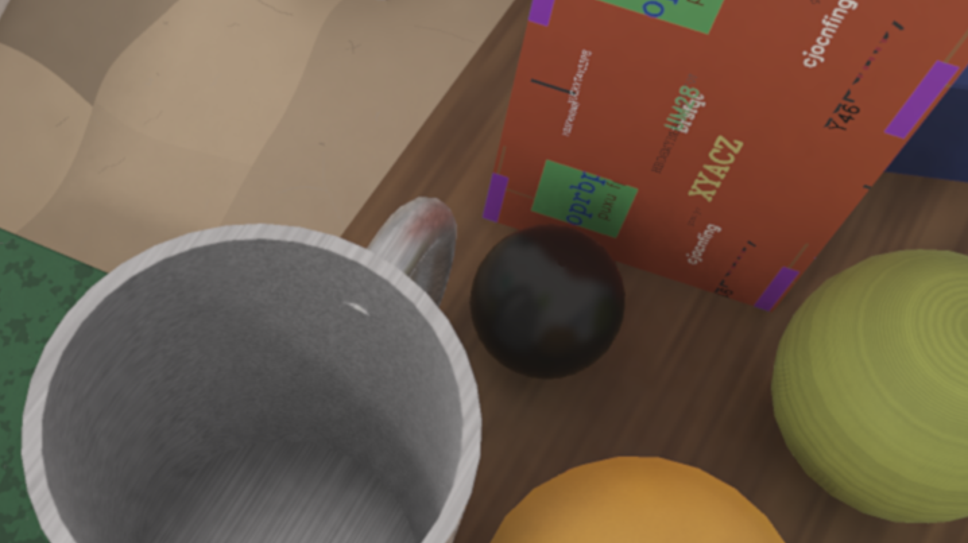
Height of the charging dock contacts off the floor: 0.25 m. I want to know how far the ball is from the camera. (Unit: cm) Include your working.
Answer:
True span ≈ 3.8 cm
Opposite edges: (478, 336), (616, 267)
Apparent span = √((616 - 478)² + (336 - 267)²) = 154 px
Focal length ≈ 1110 px
Depth = focal length × true span / apparent span = 1110 × 3.8 / 154 = 27.4 cm
